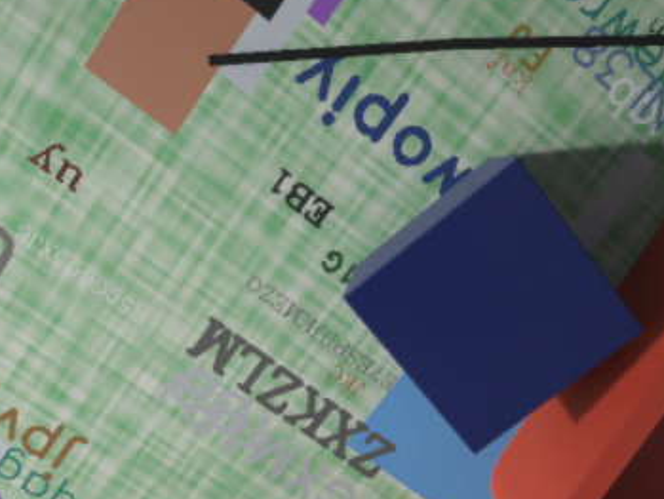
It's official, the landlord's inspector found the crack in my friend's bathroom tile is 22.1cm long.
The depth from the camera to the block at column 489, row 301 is 15.8cm.
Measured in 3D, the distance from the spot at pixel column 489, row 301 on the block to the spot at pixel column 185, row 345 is 10.8cm.
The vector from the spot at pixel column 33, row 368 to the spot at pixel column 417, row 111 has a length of 14.7cm.
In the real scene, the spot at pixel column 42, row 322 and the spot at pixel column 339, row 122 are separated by 11.4cm, point to point.
